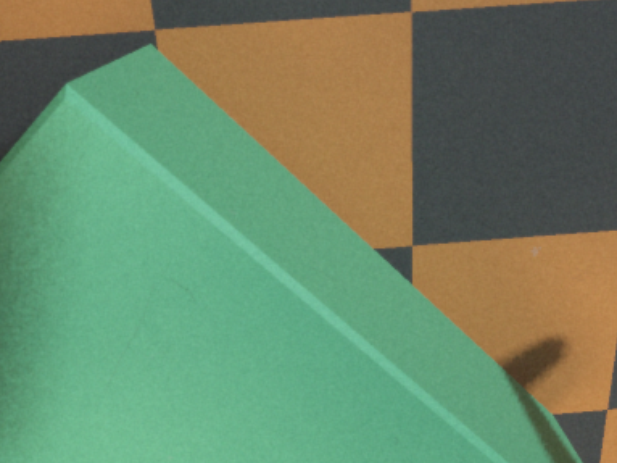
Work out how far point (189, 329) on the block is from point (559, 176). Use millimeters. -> About 65 millimetres, straight-line.
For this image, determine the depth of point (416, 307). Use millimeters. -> Roughly 92 millimetres.
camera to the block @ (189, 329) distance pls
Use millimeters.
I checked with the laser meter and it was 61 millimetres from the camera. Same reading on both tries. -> The stated value is 61 millimetres.
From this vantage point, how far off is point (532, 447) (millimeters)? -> The depth is 84 millimetres.
